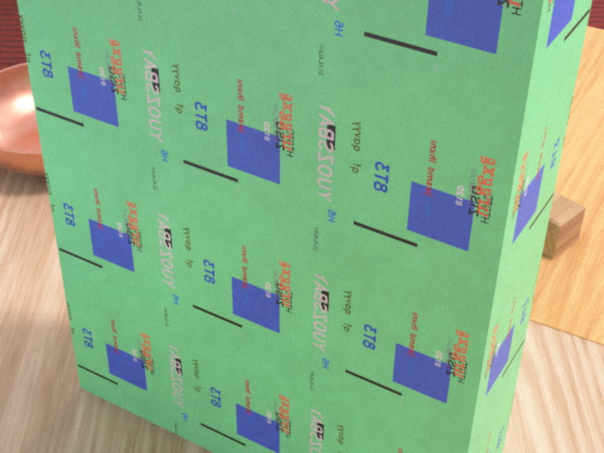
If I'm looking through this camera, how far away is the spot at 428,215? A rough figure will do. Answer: 0.36 metres.
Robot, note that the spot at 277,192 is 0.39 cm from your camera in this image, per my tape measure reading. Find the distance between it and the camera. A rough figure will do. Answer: I think there's been a mix-up: it looks like 0.39 metres, not 0.39 cm.
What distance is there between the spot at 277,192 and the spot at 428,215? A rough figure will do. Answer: 0.06 metres.
